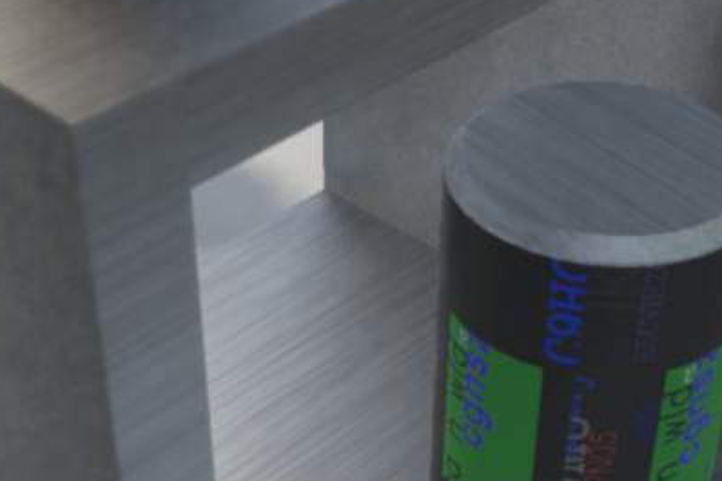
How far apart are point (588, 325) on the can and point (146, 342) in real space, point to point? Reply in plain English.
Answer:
Point (588, 325) on the can and point (146, 342) are 17.7 cm apart.
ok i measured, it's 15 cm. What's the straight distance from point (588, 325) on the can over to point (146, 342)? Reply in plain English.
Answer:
A straight line from point (588, 325) on the can to point (146, 342) would be 15 cm long.
